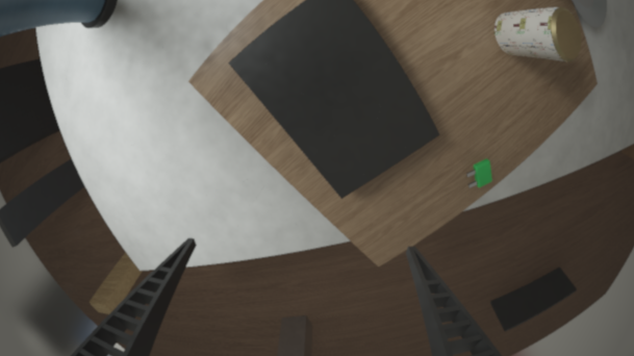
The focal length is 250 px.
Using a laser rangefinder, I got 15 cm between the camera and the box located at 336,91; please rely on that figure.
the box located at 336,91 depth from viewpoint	15 cm.
